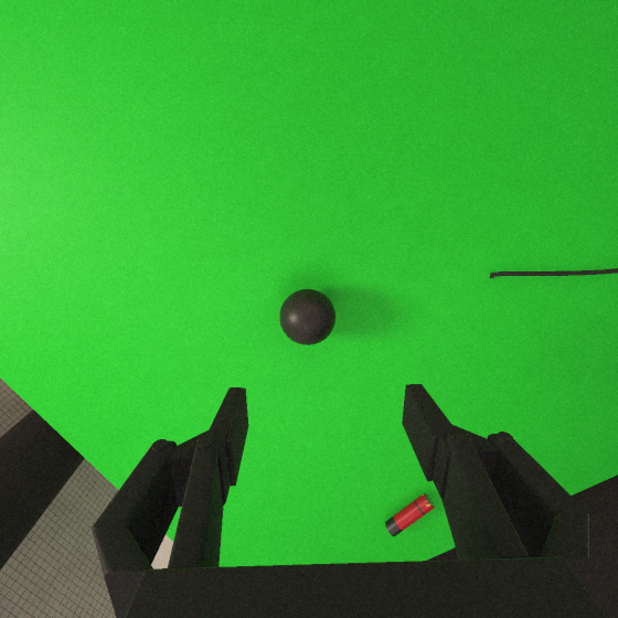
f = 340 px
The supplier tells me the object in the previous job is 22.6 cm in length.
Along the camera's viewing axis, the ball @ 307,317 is 22.2 cm out.
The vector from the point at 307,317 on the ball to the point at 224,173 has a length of 11 cm.
